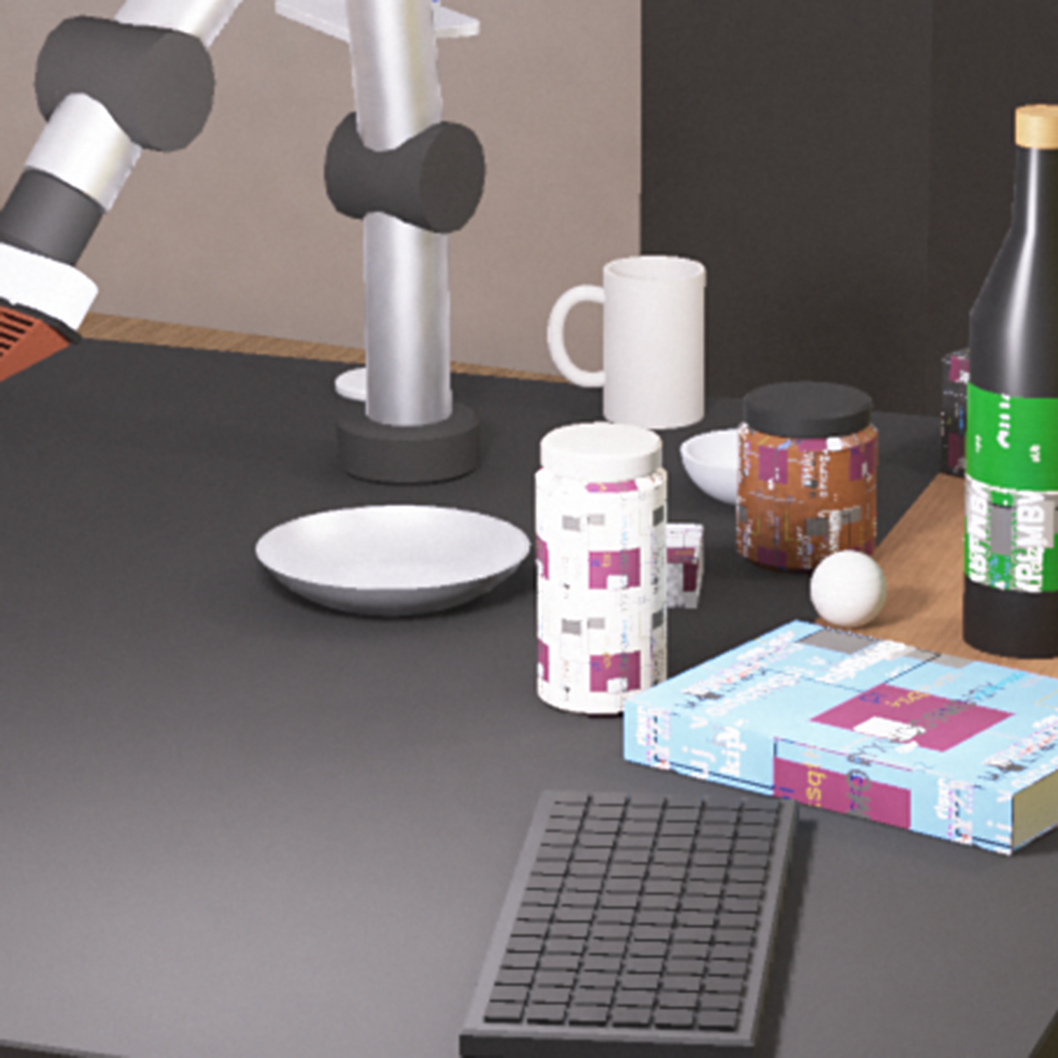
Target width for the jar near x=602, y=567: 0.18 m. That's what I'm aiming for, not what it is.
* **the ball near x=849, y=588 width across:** 0.04 m
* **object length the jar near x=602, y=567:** 0.15 m
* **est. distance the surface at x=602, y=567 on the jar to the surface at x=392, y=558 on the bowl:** 0.3 m
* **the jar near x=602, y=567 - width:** 0.07 m
